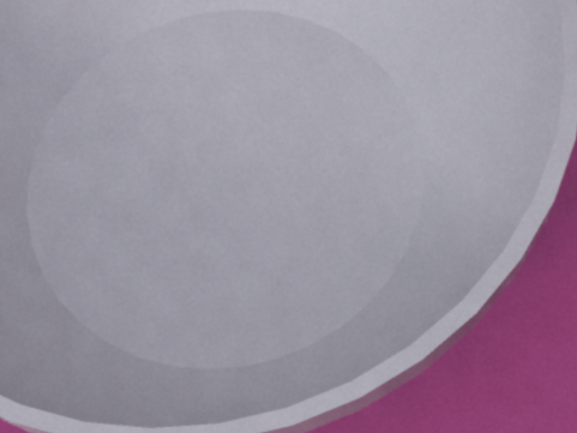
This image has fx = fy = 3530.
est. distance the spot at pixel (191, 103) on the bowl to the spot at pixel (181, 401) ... 6cm
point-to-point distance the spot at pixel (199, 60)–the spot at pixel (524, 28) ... 6cm
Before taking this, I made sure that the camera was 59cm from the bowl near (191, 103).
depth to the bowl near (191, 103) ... 59cm
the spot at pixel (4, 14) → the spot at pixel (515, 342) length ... 10cm
